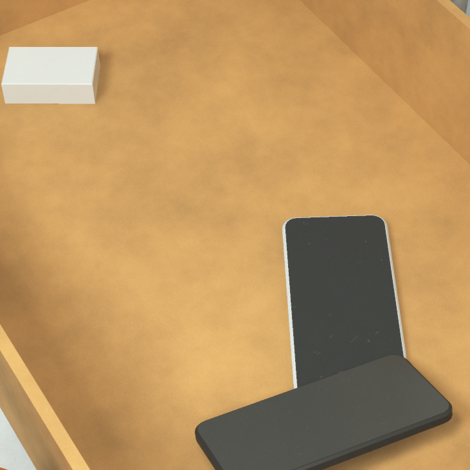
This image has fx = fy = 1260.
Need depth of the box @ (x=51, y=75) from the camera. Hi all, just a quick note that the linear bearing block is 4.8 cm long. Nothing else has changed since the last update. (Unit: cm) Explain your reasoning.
Physical size ≈ 7.5 cm
Edge pixels: (3, 74), (98, 75)
Size in the image = √((98 - 3)² + (75 - 74)²) = 95 px
Depth = focal length × physical size / size in the image = 1260 × 7.5 / 95 = 99.5 cm
